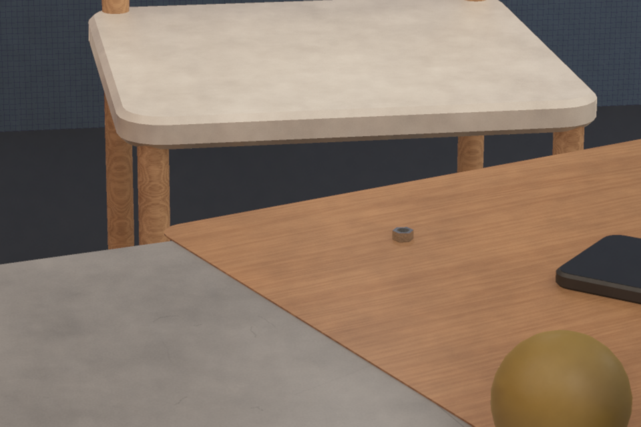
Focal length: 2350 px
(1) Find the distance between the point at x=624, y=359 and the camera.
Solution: ~106 cm
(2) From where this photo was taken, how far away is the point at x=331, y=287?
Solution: ~114.5 cm
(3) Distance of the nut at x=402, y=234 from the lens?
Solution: ~120.7 cm
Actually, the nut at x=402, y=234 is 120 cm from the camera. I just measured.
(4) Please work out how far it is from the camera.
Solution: 120 cm
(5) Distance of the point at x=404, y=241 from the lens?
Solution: ~120.1 cm
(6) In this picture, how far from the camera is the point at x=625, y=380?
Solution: ~92.7 cm
